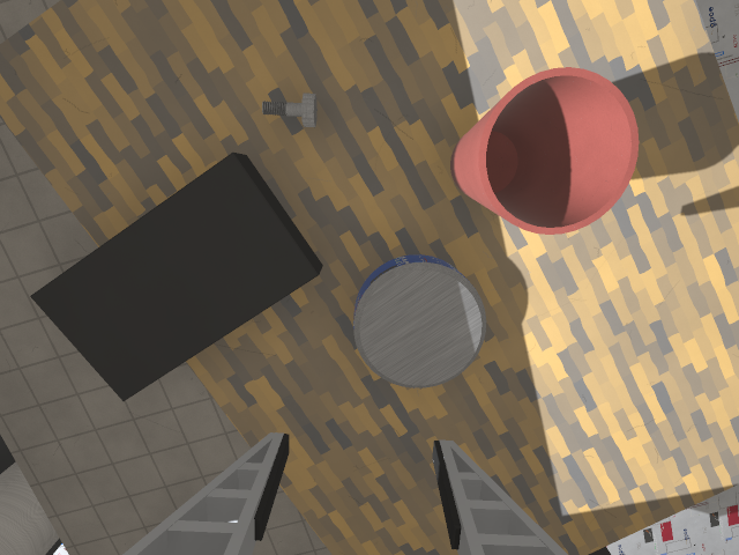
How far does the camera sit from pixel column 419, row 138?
Close to 26.5 centimeters.

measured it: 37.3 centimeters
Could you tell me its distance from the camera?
It's 37.3 centimeters away.

